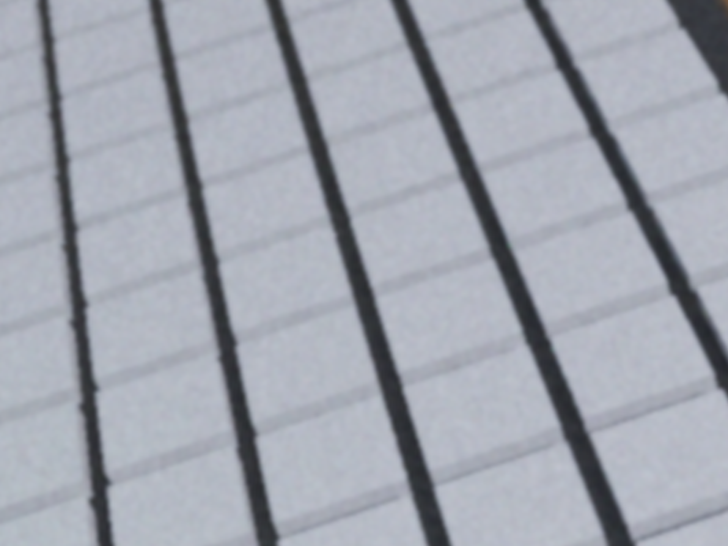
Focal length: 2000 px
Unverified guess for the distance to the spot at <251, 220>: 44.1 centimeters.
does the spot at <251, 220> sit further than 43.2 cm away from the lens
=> No
